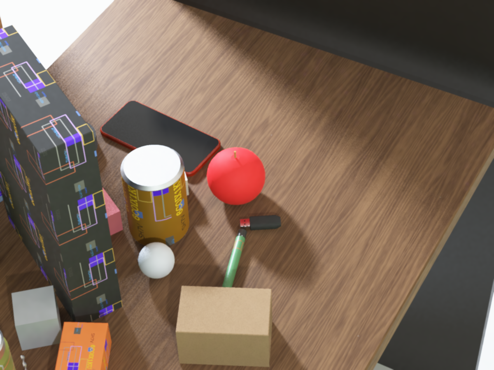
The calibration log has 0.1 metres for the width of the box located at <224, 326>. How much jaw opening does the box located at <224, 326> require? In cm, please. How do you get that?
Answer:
Real size ≈ 10.0 cm (given)
No estimate is needed, so the answer is 10.0 cm.
